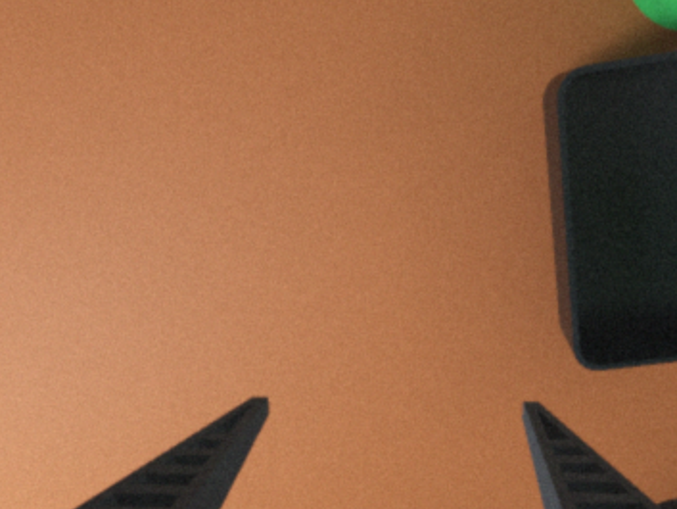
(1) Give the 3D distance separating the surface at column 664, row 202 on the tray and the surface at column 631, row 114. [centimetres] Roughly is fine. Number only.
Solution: 6
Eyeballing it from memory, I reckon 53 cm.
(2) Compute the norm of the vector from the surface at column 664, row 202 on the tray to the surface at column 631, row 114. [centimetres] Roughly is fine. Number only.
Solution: 6
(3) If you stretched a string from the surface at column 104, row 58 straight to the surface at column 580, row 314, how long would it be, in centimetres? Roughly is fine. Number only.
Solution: 32
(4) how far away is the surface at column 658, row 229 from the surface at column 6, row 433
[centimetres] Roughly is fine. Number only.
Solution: 47
